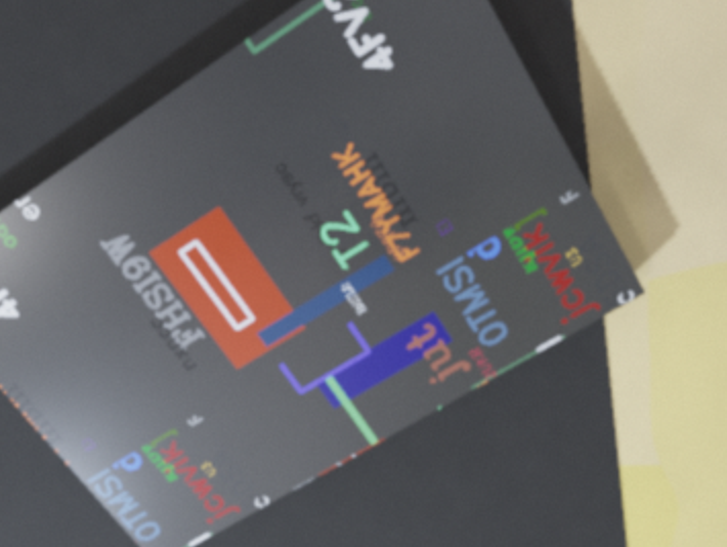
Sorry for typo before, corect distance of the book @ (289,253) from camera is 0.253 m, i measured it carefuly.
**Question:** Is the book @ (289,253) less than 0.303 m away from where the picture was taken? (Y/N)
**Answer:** Y

